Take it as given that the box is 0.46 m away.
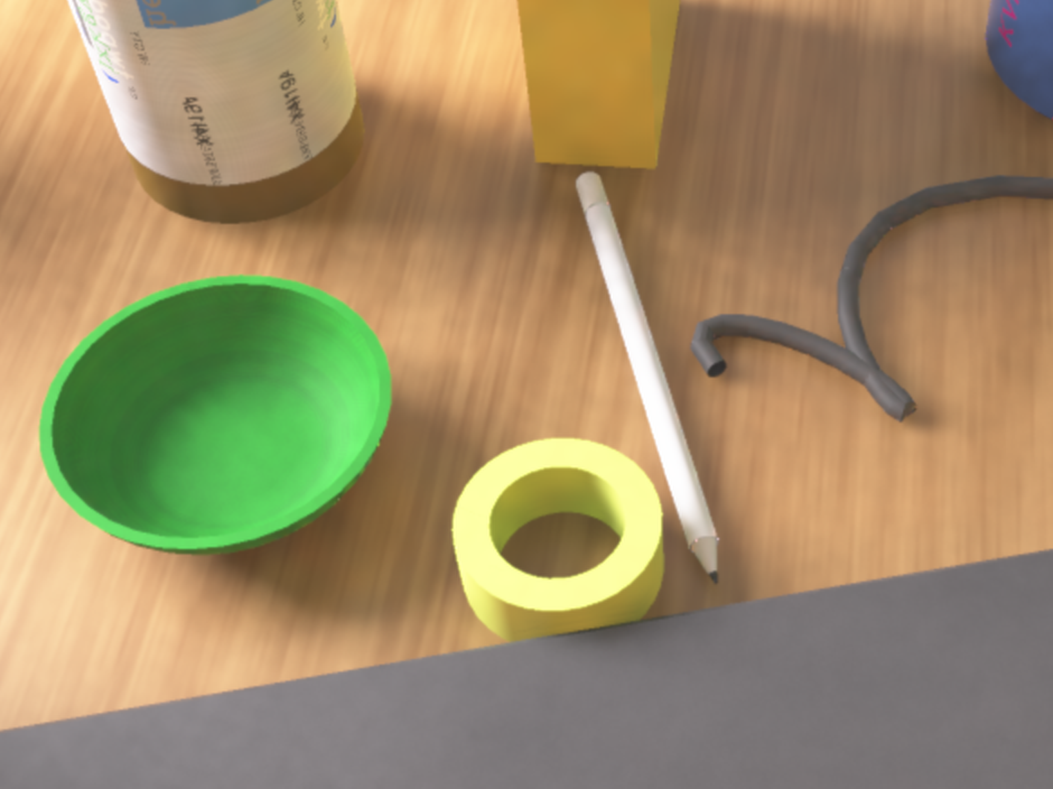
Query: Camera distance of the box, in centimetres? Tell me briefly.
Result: 46 cm, going by the figure you gave.
